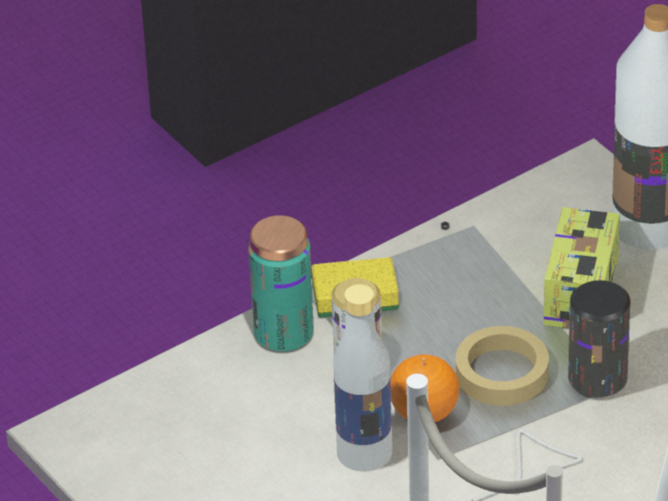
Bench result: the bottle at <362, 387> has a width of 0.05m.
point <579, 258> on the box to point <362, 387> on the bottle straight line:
0.3m
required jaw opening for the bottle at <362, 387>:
0.05m
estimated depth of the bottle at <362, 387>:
3.11m
